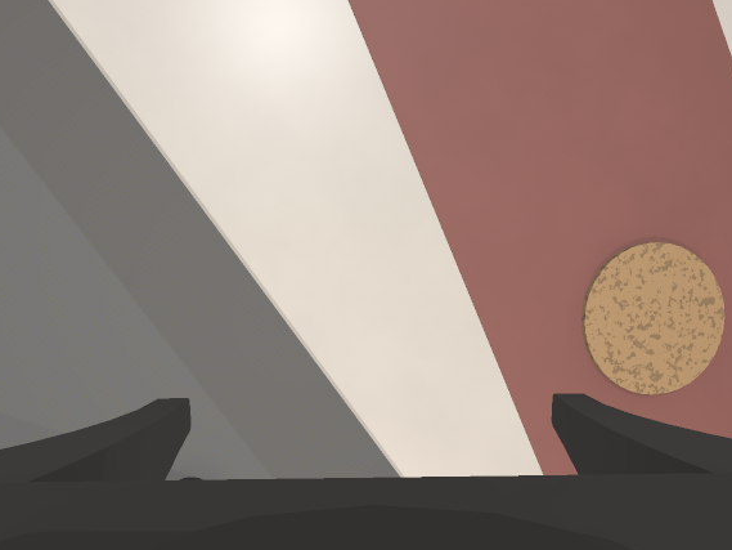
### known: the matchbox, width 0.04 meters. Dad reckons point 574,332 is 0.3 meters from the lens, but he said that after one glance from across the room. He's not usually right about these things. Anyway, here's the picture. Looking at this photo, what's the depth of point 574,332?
About 0.35 meters

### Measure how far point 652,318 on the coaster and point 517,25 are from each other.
About 0.18 meters

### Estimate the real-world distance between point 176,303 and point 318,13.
About 0.78 meters

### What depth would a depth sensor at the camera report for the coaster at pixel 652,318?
About 0.35 meters

